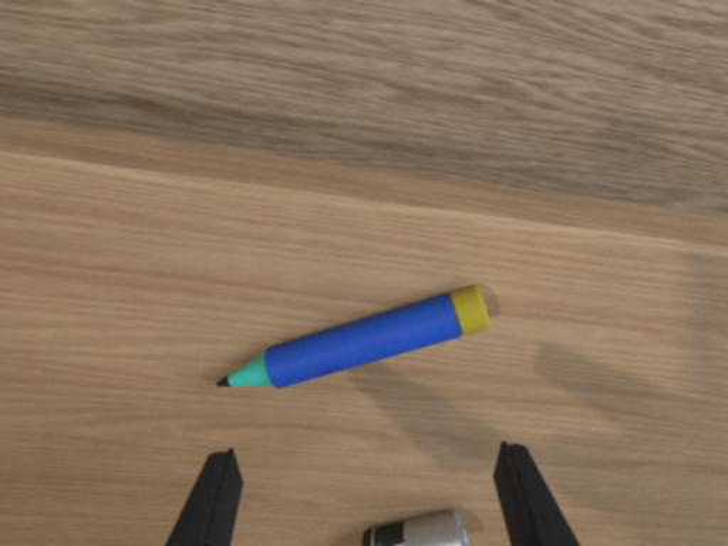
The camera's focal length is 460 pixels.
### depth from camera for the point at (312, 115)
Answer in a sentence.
Along the camera's viewing axis, the point at (312, 115) is 0.725 m out.

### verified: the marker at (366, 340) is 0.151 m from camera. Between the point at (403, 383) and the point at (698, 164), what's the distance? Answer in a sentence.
The straight-line distance between the point at (403, 383) and the point at (698, 164) is 0.865 m.

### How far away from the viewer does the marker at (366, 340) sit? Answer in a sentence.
Along the camera's viewing axis, the marker at (366, 340) is 0.151 m out.

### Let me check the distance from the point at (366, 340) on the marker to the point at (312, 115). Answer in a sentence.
The straight-line distance between the point at (366, 340) on the marker and the point at (312, 115) is 0.642 m.

